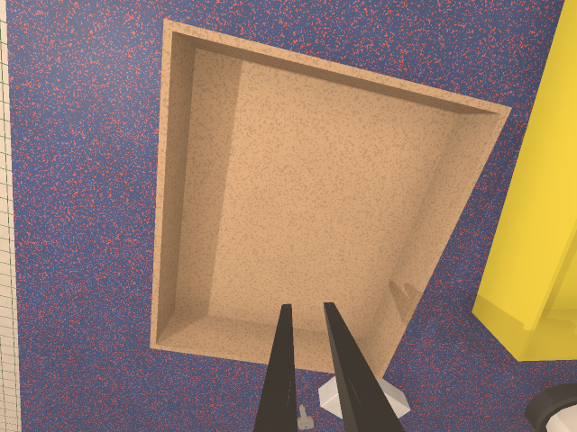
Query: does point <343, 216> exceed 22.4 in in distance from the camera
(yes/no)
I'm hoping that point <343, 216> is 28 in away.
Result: No
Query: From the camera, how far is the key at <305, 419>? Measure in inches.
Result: Approximately 14.4 in.
